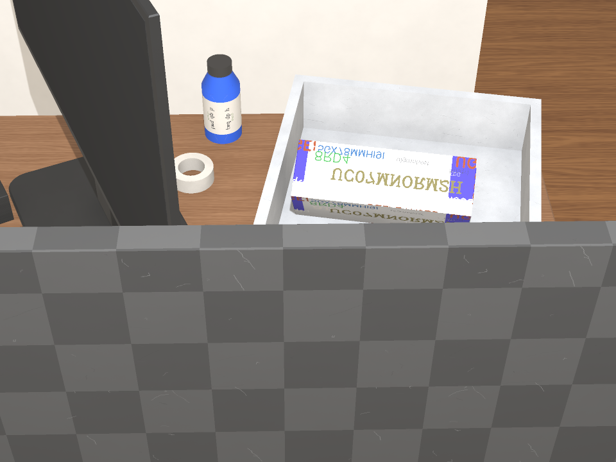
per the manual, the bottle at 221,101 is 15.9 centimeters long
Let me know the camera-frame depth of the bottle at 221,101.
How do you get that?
Physical size = 15.9 cm (your figure)
Edges: (219, 54), (223, 143)
Apparent size = sqrt((223 - 219)**2 + (143 - 54)**2) = 89 px
Focal length ~ 1070 px
Distance = focal length * physical size / apparent size = 1070 * 15.9 / 89 = 191.2 cm
